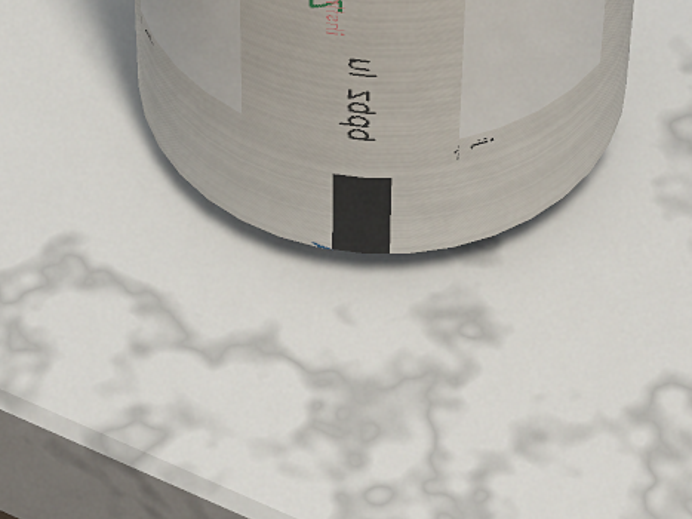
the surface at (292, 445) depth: 56.8 cm.
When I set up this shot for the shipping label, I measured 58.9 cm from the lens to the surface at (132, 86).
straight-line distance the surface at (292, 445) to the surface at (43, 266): 4.9 cm.
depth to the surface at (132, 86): 58.9 cm.
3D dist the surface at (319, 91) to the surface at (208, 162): 3.1 cm.
